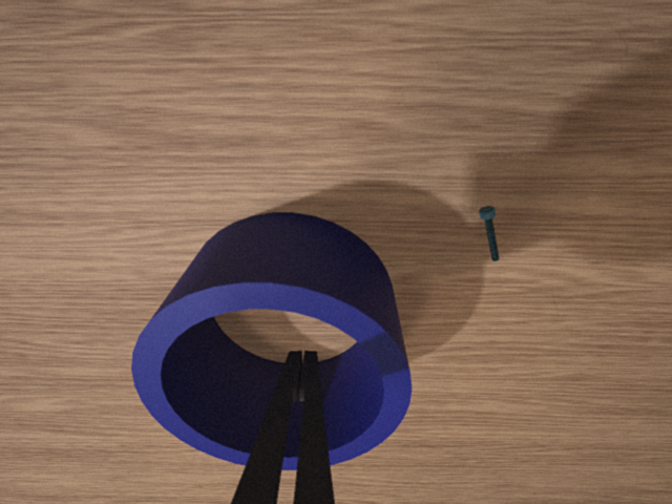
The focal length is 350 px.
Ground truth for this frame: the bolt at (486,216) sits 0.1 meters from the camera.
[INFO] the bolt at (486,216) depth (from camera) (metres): 0.1
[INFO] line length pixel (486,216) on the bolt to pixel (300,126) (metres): 0.06
